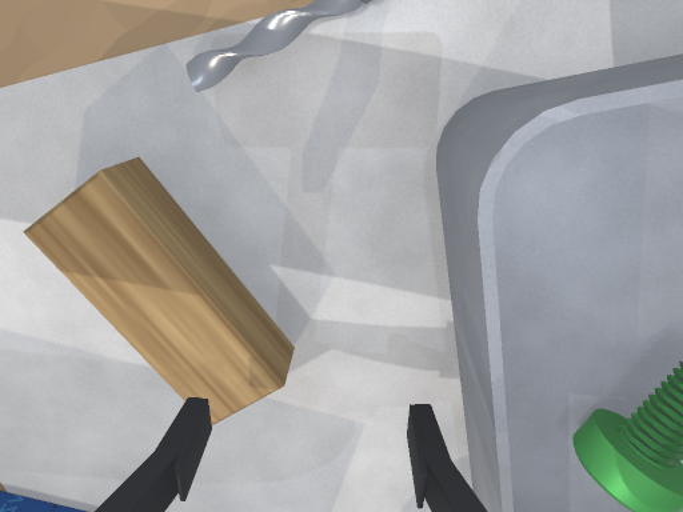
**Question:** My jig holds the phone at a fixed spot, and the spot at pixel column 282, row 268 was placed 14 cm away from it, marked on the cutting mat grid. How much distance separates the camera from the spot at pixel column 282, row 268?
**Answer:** 14 cm

